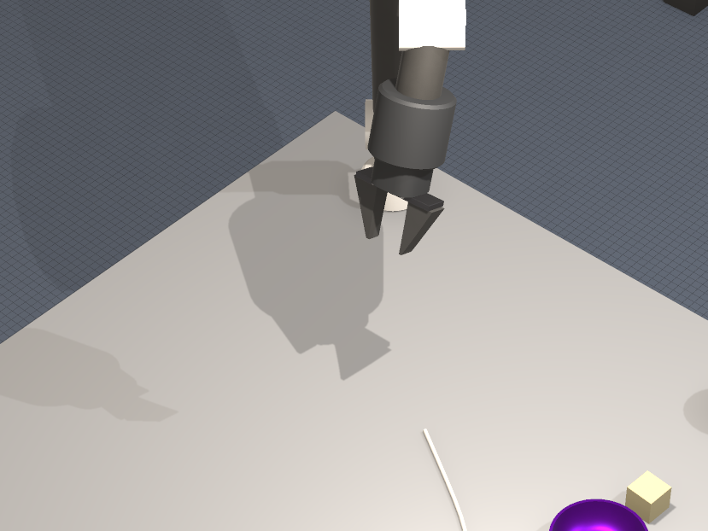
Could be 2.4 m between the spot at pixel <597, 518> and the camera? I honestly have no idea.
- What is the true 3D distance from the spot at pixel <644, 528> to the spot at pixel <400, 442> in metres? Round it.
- roughly 0.3 m
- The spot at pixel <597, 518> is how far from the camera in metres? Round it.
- roughly 2 m
